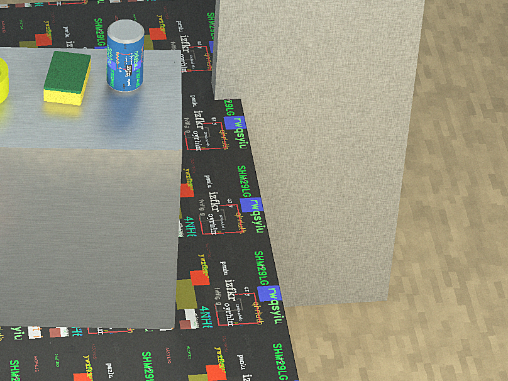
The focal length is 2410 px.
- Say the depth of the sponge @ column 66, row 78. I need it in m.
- 4.32m
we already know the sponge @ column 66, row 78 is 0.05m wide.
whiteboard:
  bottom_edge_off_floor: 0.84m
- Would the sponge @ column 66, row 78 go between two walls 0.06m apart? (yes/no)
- yes
